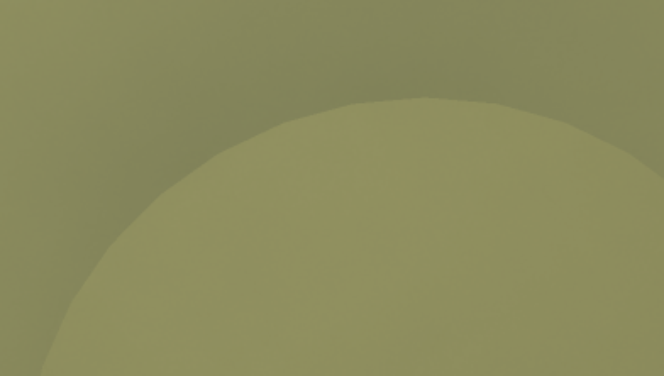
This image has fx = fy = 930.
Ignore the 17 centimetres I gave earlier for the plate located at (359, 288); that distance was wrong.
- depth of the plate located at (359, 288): 16.2 centimetres
